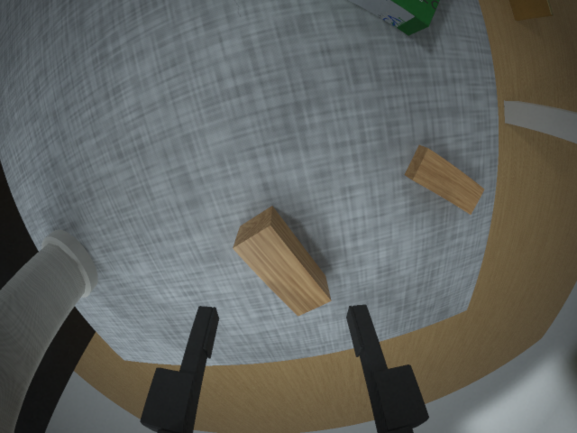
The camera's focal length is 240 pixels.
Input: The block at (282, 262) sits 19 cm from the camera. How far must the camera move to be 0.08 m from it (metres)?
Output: 0.11 m.
